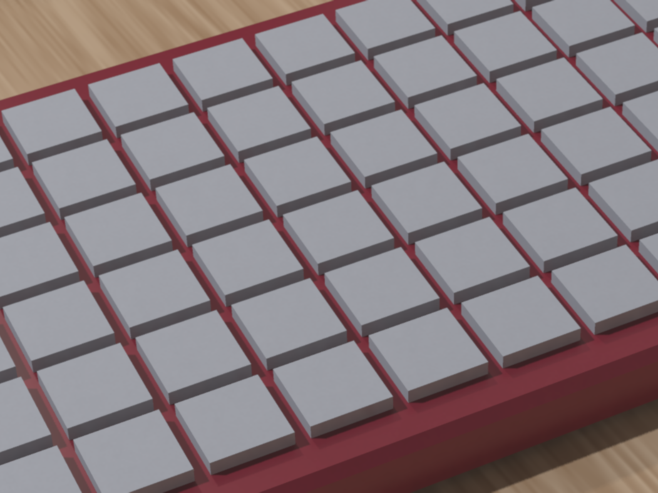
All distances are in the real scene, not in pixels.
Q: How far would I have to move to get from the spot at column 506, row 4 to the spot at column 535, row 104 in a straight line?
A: 1.4in
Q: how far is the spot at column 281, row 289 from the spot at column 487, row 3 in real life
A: 3.9in
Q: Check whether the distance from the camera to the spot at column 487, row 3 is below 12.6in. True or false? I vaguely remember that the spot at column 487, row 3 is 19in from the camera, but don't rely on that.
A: false
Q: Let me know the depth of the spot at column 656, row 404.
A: 16.1in
